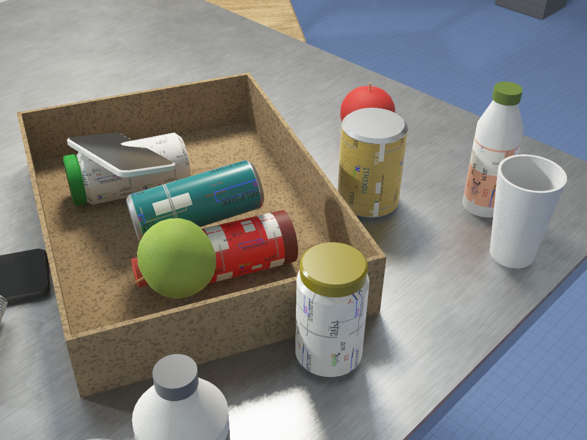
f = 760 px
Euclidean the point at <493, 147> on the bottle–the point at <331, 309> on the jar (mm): 312
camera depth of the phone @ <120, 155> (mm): 842
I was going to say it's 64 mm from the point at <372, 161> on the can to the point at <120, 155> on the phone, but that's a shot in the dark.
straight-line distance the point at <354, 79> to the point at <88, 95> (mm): 398
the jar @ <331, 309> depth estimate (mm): 638
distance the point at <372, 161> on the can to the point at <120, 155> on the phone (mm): 280
